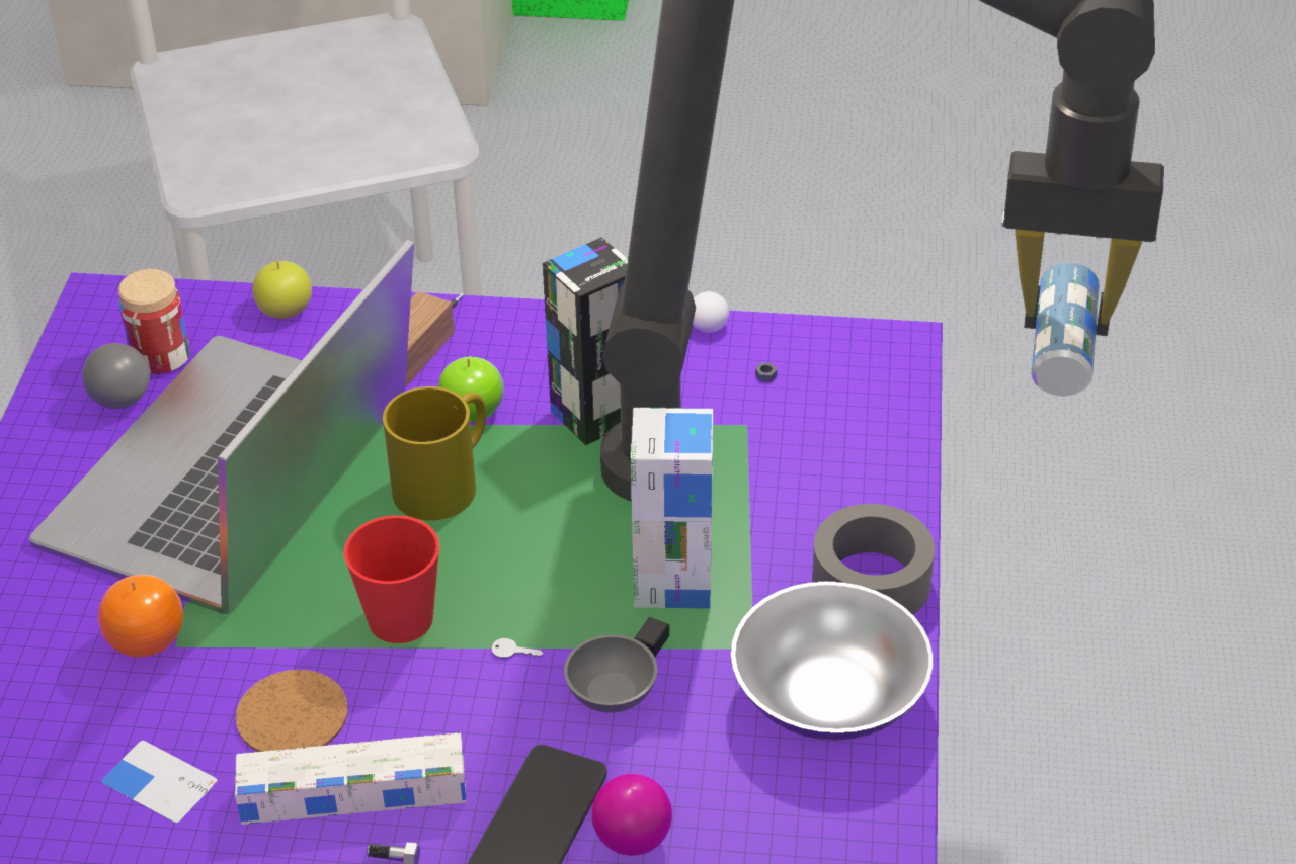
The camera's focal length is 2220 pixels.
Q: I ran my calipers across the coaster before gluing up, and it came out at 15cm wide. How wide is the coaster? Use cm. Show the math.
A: Real size ~ 15.0 cm (your figure)
Answer: 15.0 cm
